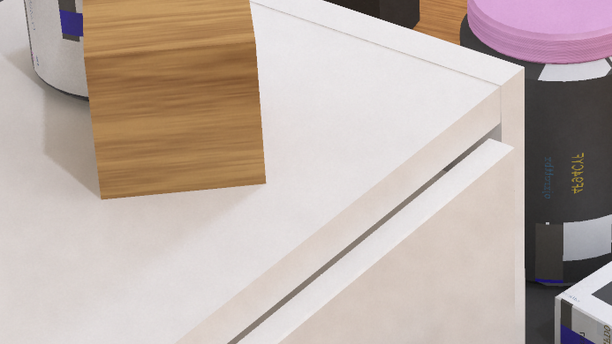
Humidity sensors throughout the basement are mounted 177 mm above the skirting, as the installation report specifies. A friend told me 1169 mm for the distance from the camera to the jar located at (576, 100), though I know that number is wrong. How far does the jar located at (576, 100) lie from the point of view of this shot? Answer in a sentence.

The distance from the camera to the jar located at (576, 100) is 969 mm.

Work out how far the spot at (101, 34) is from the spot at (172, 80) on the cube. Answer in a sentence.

From the spot at (172, 80) on the cube to the spot at (101, 34) it is 31 mm.

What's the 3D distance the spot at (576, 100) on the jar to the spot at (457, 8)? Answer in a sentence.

In the real scene, the spot at (576, 100) on the jar and the spot at (457, 8) are separated by 1568 mm, point to point.

